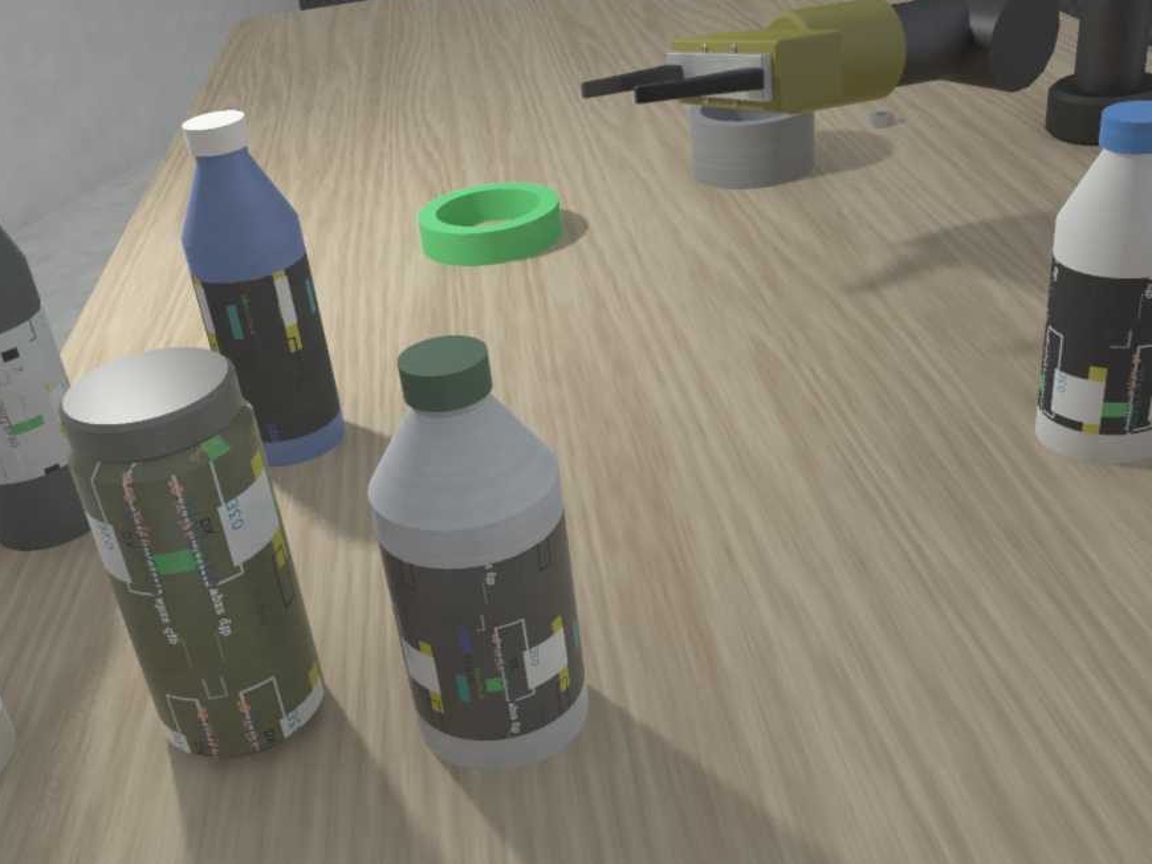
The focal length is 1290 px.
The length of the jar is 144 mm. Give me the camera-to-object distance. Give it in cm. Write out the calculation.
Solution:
Physical size = 14.4 cm, as given
Opposite edges: (133, 354), (264, 749)
Size in pixels = sqrt((264 - 133)**2 + (749 - 354)**2) = 416 px
Distance = focal length * physical size / size in pixels = 1290 * 14.4 / 416 = 44.7 cm
